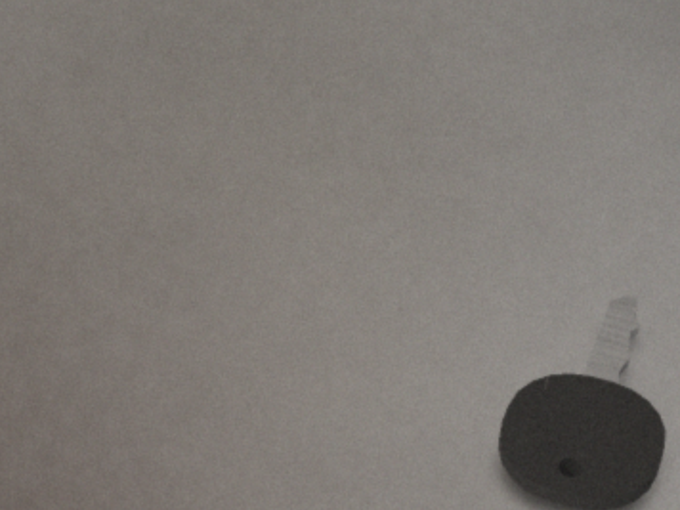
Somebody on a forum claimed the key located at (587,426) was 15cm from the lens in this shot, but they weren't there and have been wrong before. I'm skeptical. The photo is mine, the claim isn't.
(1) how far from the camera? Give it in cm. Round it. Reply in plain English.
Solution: The depth of the key located at (587,426) is 22cm.
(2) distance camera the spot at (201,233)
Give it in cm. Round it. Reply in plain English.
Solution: Measured from the camera, the spot at (201,233) is 26cm away.
